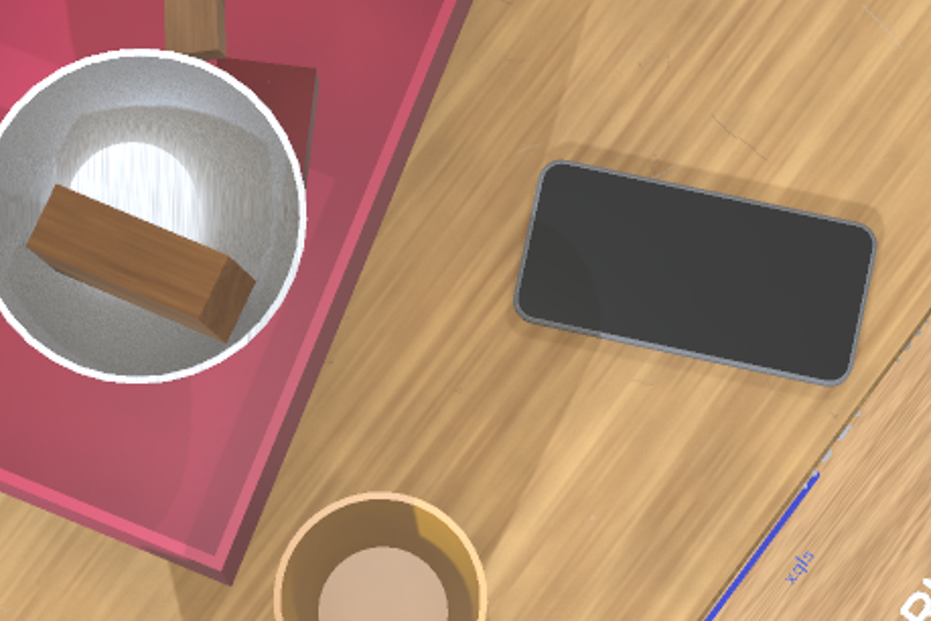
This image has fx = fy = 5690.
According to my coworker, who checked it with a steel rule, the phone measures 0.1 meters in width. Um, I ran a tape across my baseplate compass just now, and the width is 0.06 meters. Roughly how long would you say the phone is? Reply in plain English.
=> It's 0.21 meters long.
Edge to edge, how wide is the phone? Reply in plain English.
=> Using the given value, 0.1 meters.
